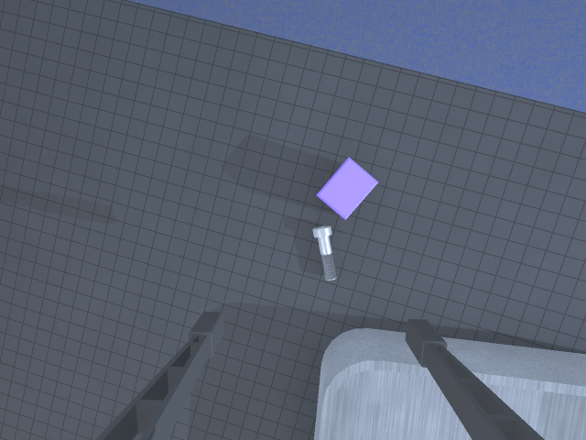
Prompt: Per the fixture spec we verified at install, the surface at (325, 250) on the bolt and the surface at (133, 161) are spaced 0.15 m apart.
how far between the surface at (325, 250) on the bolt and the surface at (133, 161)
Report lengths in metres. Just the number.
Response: 0.15

